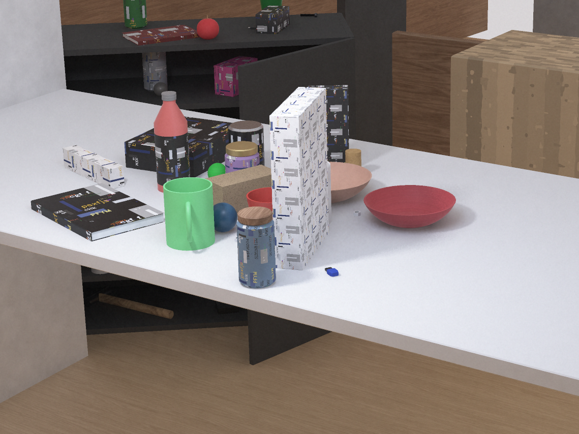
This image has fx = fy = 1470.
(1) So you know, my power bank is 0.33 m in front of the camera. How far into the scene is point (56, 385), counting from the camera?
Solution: 3.94 m.
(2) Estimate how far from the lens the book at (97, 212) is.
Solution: 2.87 m.
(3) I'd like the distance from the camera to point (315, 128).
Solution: 2.63 m.
